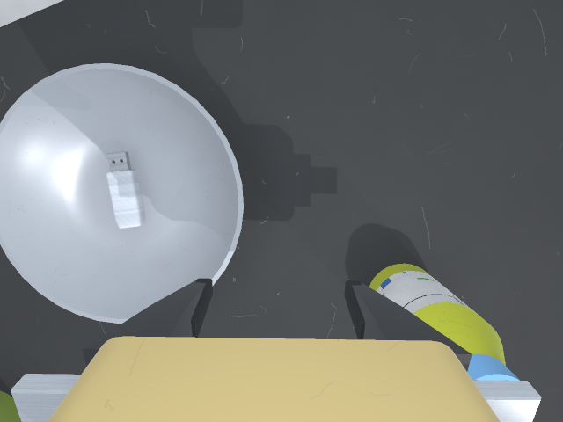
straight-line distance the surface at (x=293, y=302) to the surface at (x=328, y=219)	66 millimeters
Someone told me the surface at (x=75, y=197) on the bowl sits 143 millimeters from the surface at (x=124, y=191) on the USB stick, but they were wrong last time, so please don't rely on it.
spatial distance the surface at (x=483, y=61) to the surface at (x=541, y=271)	148 millimeters
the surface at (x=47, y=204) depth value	213 millimeters
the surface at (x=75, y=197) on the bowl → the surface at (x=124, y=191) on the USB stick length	40 millimeters
